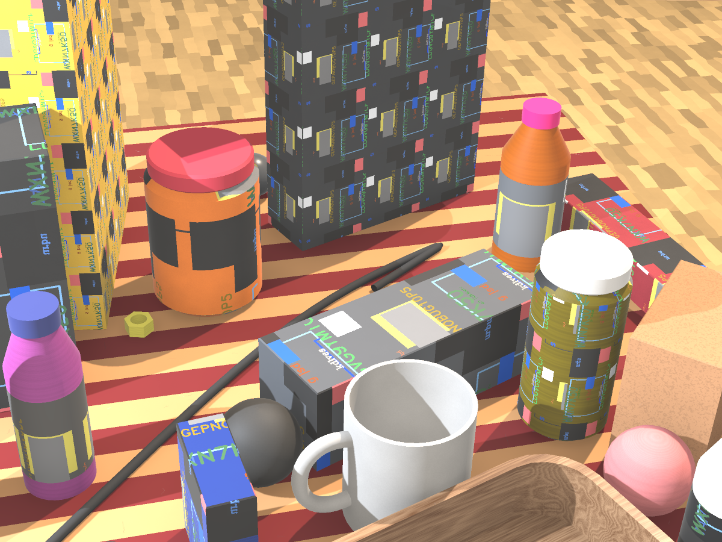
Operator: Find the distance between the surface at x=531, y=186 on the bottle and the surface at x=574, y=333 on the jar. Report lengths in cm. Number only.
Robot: 21.2
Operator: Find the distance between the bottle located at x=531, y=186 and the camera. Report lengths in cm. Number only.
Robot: 91.4
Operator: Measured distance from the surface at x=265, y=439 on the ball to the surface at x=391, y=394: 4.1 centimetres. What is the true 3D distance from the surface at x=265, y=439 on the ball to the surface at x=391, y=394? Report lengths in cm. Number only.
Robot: 4.1
